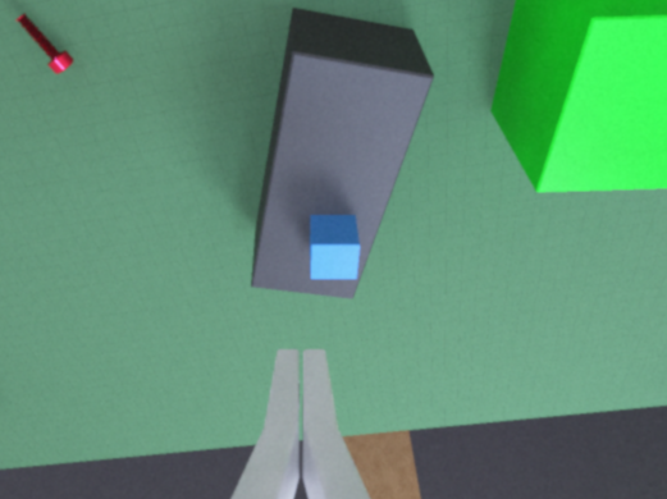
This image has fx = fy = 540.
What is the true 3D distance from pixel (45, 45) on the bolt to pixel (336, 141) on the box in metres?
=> 0.122 meters
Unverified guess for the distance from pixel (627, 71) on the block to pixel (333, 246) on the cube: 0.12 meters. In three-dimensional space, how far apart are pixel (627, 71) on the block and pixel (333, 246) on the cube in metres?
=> 0.112 meters
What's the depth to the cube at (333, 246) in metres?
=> 0.212 meters
